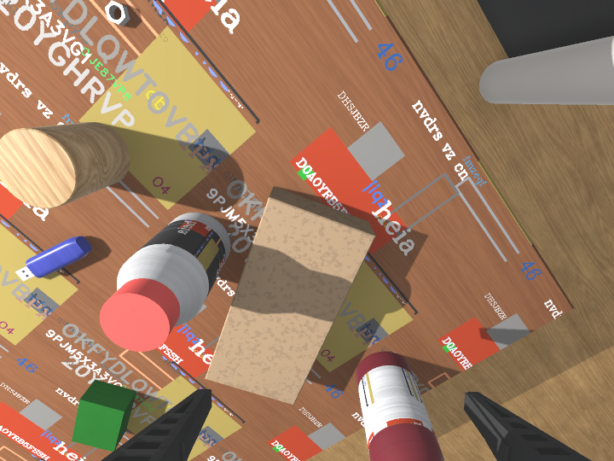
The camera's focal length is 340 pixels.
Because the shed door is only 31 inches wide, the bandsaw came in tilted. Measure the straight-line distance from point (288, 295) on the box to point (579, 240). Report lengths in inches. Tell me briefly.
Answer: Around 39.5 inches.
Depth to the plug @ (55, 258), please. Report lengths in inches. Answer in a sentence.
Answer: The plug @ (55, 258) sits about 8.8 inches away.
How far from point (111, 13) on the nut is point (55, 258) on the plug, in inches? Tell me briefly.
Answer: 6 inches
